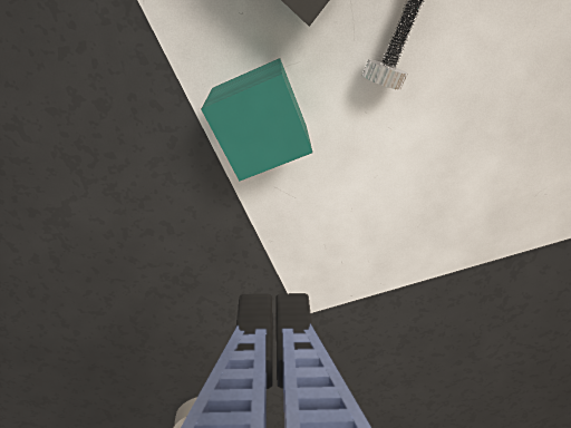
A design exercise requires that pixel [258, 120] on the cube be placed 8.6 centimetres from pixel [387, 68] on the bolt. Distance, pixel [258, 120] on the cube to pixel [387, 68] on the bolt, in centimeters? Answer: 7.7
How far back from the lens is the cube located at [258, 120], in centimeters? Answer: 19.7
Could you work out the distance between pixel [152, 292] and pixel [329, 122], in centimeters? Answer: 20.2
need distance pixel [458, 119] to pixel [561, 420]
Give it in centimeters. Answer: 42
